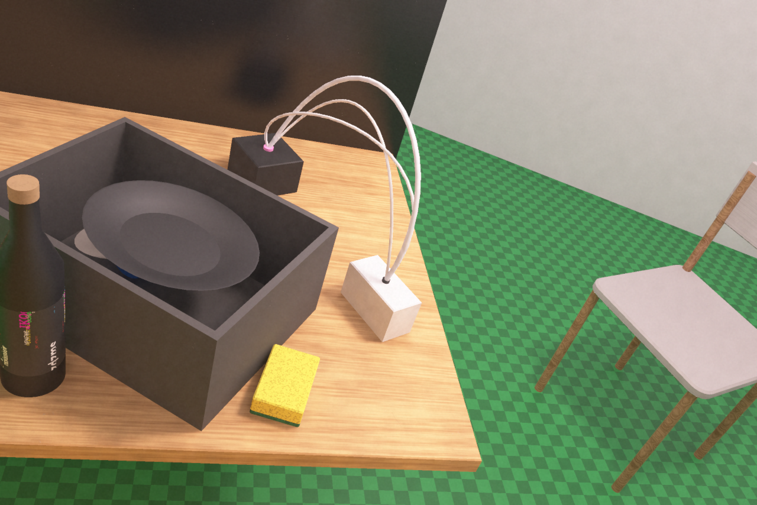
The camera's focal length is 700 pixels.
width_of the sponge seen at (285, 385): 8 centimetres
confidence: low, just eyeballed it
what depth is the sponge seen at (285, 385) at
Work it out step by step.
Actual size ≈ 7.0 cm
Endpoints: (260, 377), (309, 392)
Apparent size = √((309 − 260)² + (392 − 377)²) = 51 px
Depth = focal length × actual size ÷ apparent size = 700 × 7.0 ÷ 51 = 96.1 cm
